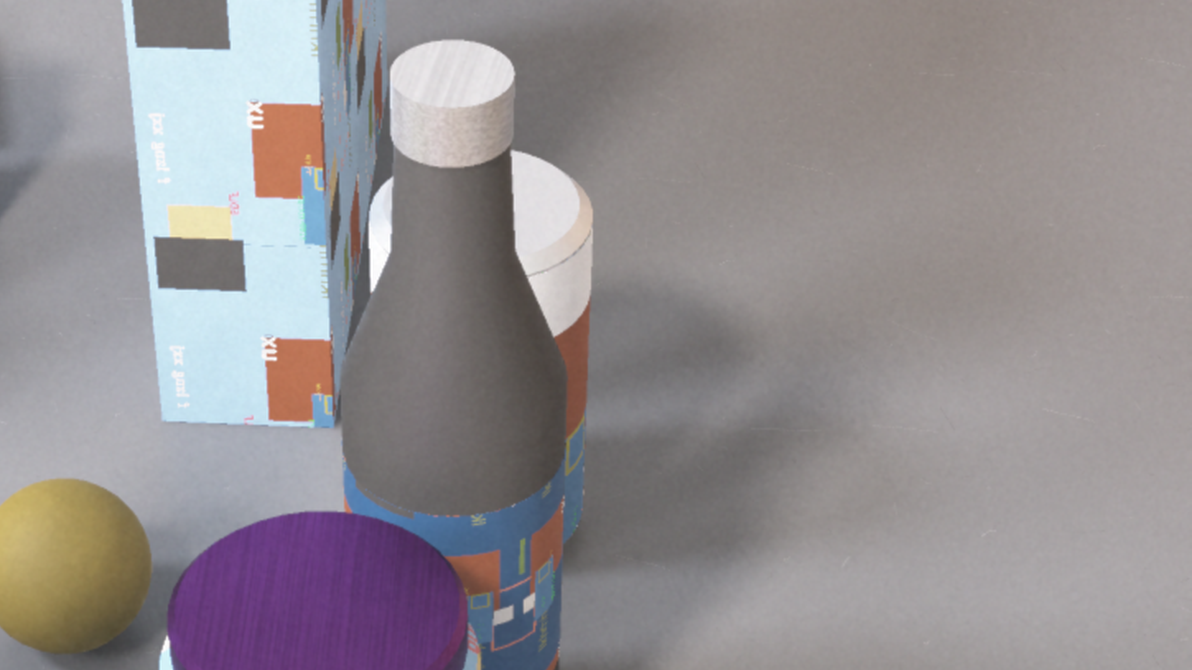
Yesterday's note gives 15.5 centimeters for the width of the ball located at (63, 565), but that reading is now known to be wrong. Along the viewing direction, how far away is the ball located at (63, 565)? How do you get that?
Real span: about 5.2 cm
Edges: (2, 627), (126, 504)
Span in pixels = sqrt((126 - 2)^2 + (627 - 504)^2) = 175 px
Focal length: about 2760 px
Distance from the camera = focal length * real span / span in pixels = 2760 * 5.2 / 175 = 82.0 cm
